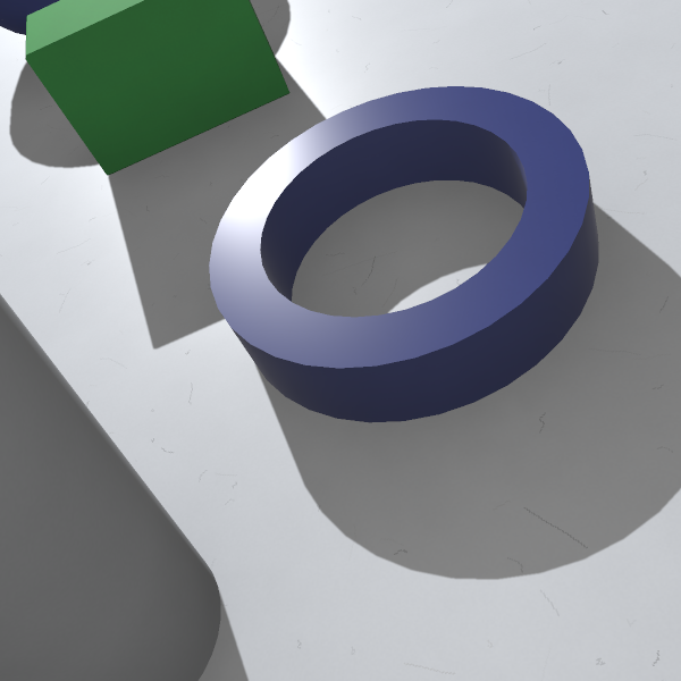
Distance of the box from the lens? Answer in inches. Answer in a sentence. Along the camera's viewing axis, the box is 12.1 in out.
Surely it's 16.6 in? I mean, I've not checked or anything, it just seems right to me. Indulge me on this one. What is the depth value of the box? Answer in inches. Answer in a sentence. The box is at a depth of 12.1 in.
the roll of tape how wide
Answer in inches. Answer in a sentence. Measured across, the roll of tape comes to 3.9 in.
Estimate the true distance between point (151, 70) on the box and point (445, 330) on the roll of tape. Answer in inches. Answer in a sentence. Between point (151, 70) on the box and point (445, 330) on the roll of tape, the distance is 6.9 in.
